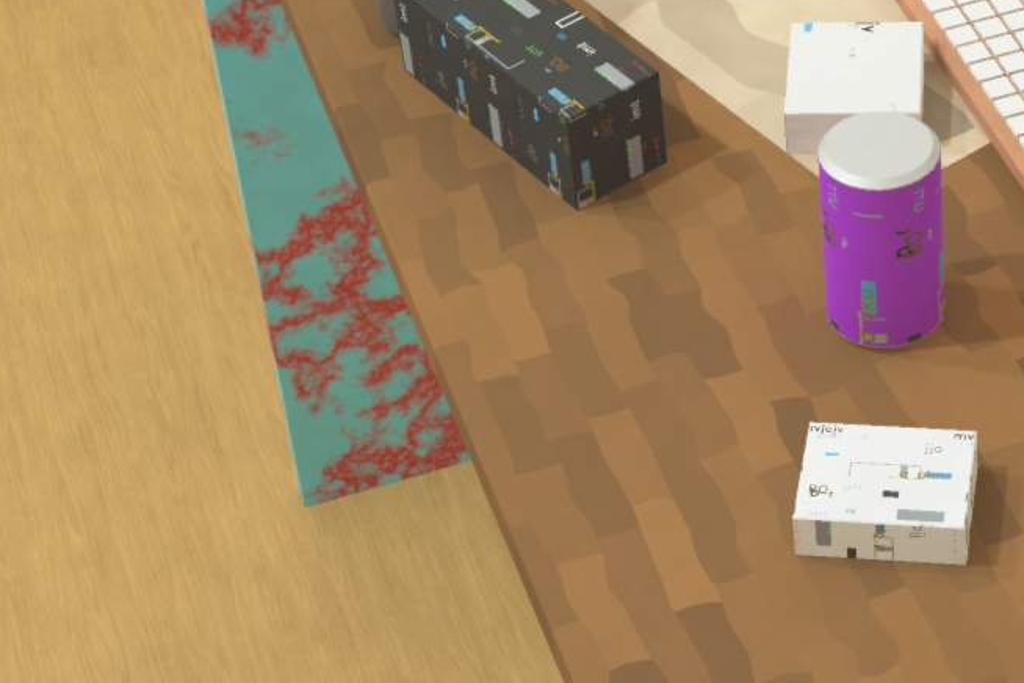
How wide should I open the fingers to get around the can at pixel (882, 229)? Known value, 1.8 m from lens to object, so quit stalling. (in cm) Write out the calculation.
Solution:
Depth ≈ 180.0 cm (from the question)
Opposite edges: (822, 231), (941, 227)
Apparent size = √((941 - 822)² + (231 - 227)²) = 119 px
Focal length ≈ 3250 px
Actual size = depth · apparent size / focal length = 180.0 · 119 / 3250 = 6.6 cm
